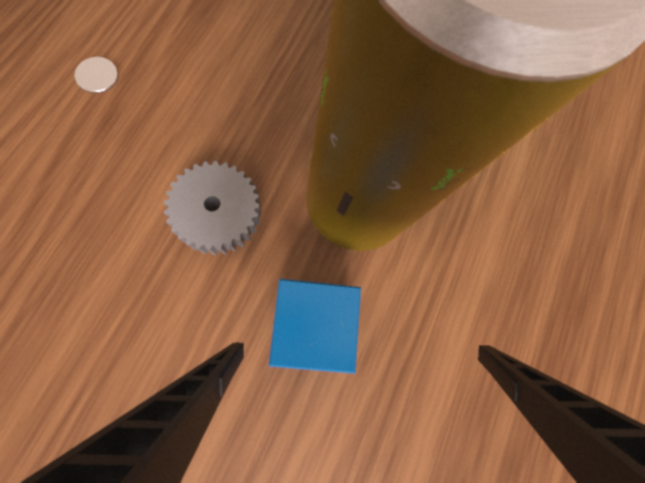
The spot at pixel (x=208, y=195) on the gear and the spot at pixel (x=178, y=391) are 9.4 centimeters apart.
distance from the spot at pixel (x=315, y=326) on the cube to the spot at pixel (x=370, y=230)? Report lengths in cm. Roughly 4.3 centimeters.
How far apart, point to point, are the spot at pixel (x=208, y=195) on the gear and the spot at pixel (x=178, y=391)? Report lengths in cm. 9.4 centimeters.
